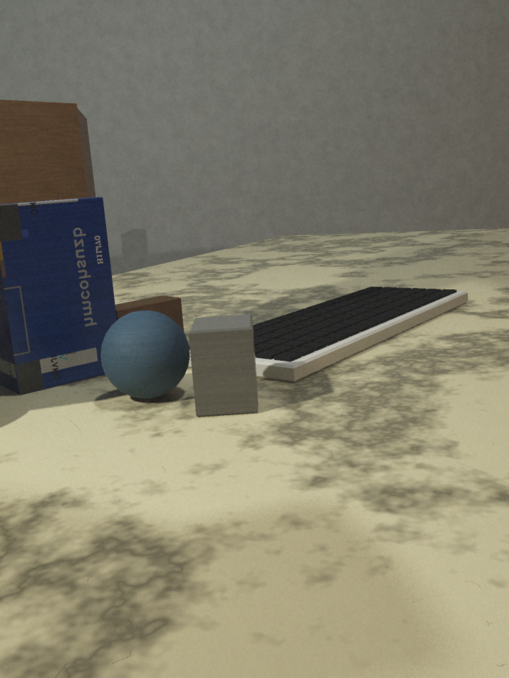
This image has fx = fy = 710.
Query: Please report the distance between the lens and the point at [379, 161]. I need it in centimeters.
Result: 411.2 cm.
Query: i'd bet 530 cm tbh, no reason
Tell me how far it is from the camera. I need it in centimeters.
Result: About 411.2 cm.
